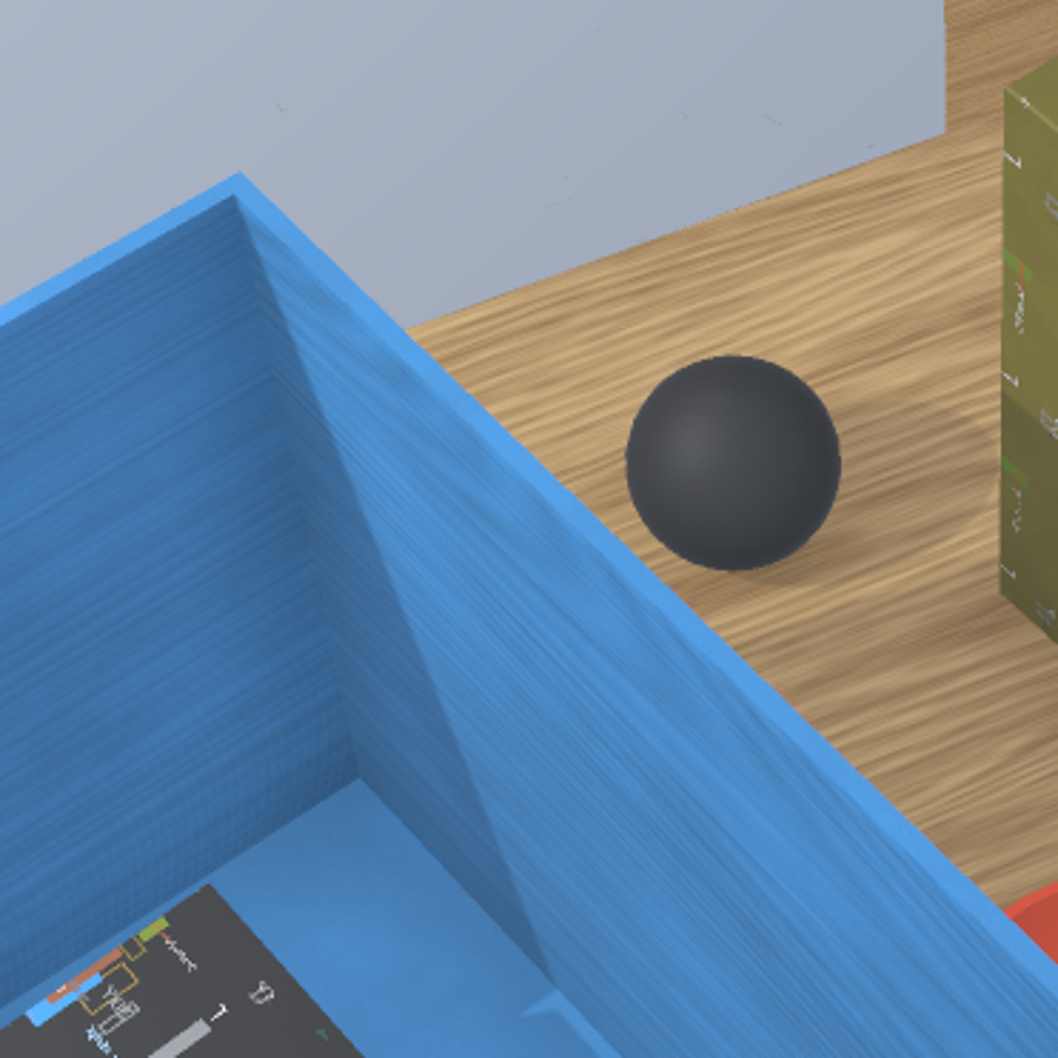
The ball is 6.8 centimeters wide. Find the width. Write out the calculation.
Actual span = 6.8 cm, as given
Answer: 6.8 cm
